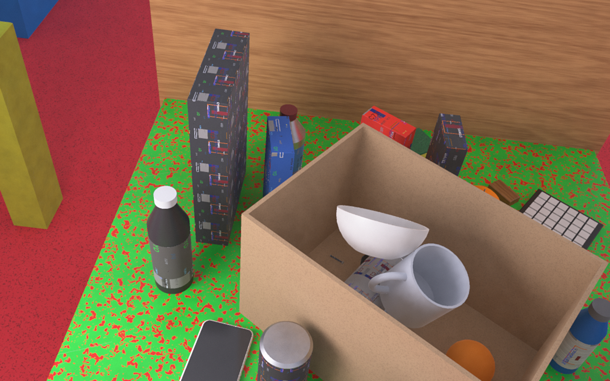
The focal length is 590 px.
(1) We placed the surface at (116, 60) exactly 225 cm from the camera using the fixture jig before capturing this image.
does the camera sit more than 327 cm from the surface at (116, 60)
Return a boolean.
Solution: False
